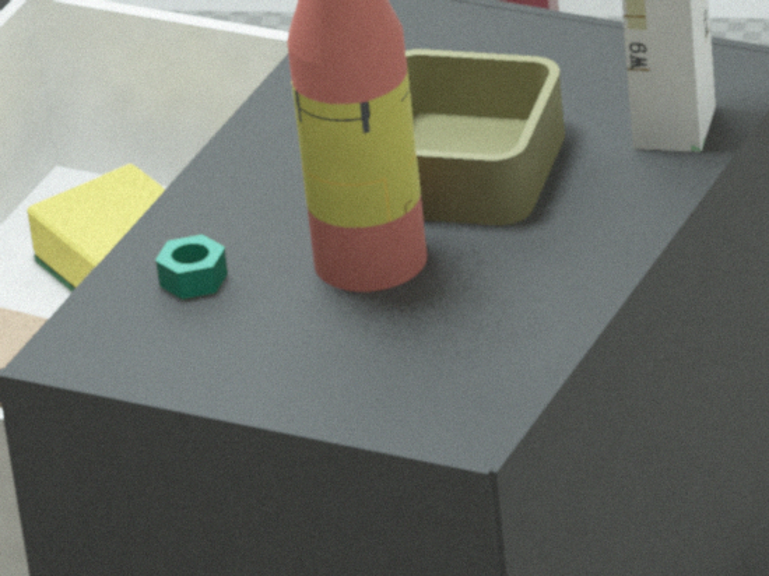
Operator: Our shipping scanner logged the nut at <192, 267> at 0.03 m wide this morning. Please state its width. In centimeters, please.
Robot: 3 cm.
